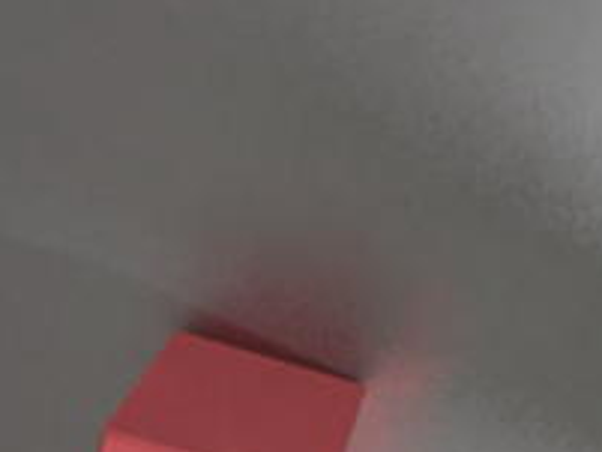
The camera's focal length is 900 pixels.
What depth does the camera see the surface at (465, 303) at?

0.221 m

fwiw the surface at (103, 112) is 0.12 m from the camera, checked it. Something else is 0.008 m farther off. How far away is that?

0.128 m

